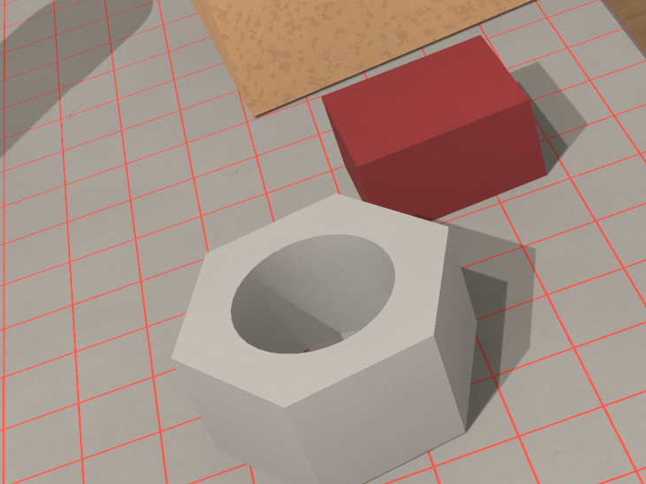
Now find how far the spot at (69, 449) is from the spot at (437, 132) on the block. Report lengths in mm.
~78 mm
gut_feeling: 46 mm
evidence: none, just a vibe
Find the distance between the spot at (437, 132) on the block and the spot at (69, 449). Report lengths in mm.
~78 mm
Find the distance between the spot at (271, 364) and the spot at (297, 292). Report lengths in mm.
~26 mm
